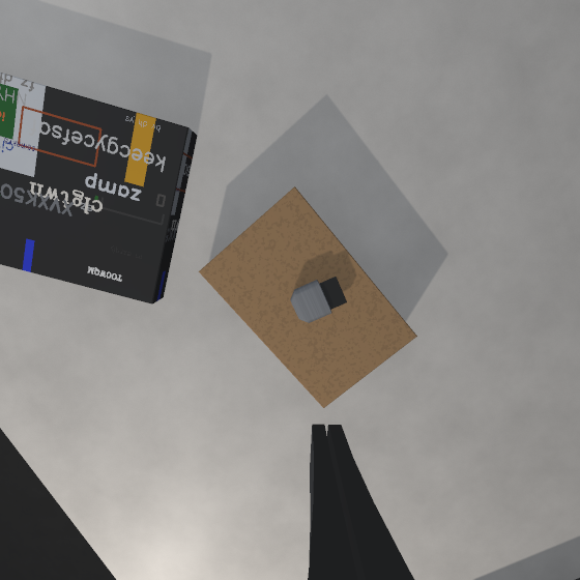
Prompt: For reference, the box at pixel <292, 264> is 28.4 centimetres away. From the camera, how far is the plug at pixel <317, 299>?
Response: Depth: 27.7 centimetres.

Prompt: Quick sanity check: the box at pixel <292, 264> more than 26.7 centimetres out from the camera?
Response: yes

